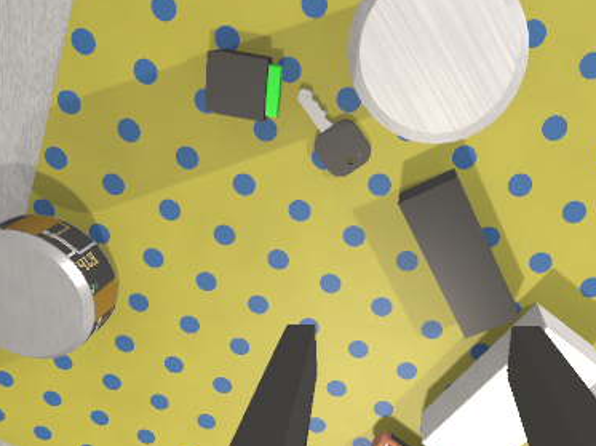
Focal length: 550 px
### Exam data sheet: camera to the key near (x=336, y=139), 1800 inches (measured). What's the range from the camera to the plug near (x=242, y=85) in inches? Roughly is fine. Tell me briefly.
About 12 inches.

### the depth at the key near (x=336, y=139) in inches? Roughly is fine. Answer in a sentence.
That 1800 inches doesn't fit this picture. I'd estimate 12 inches.

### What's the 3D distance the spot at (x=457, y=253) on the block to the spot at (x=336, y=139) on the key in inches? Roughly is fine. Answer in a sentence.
I get 4 inches.

